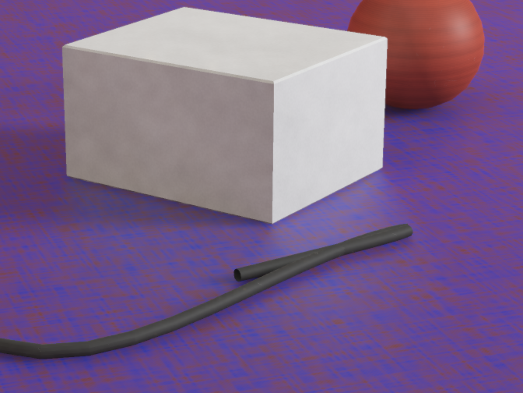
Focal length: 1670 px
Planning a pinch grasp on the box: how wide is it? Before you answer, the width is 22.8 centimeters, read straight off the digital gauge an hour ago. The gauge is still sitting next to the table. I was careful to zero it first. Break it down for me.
Actual size ≈ 22.8 cm (given)
There's nothing to calculate: the width is 22.8 cm.
